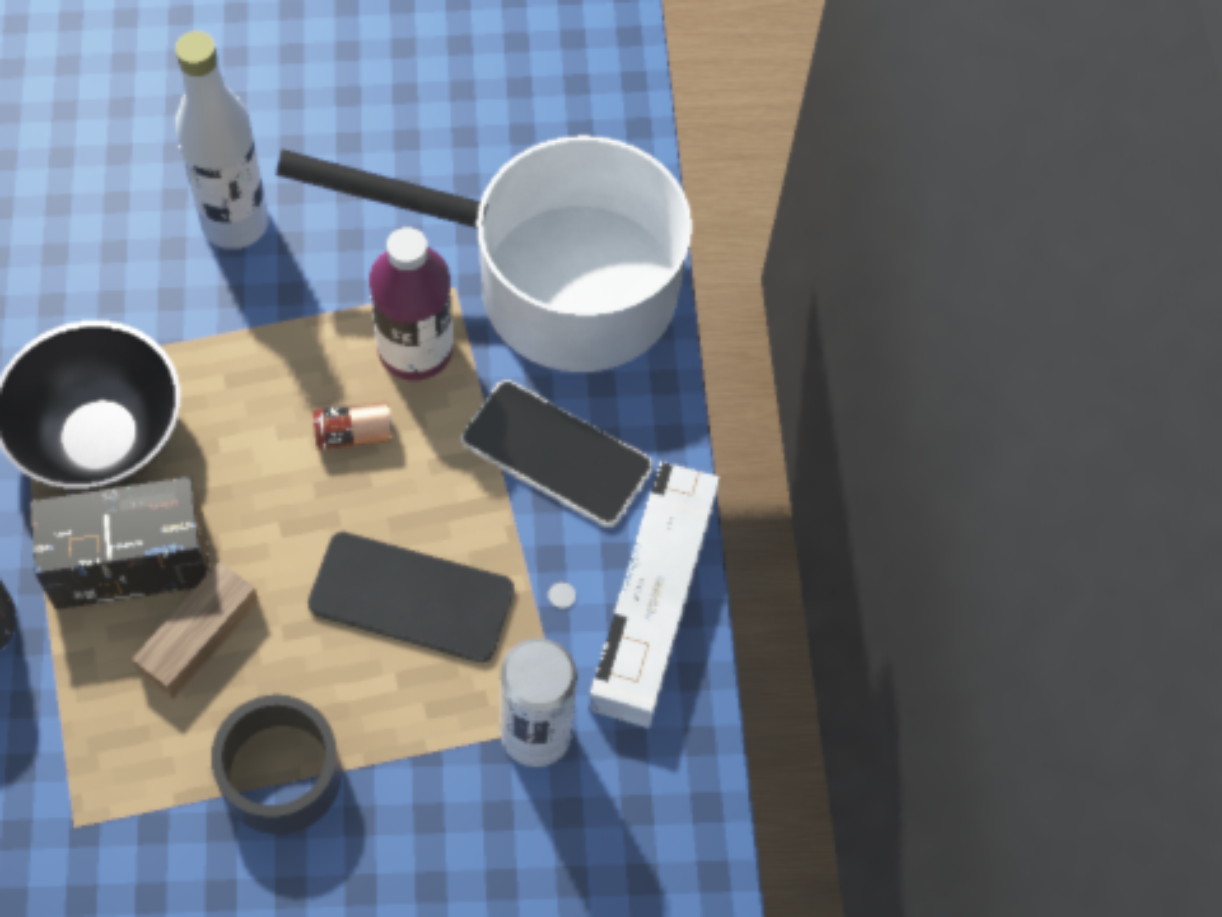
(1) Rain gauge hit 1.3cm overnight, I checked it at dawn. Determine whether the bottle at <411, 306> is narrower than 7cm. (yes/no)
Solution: yes
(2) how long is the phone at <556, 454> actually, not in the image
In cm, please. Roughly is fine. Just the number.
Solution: 14
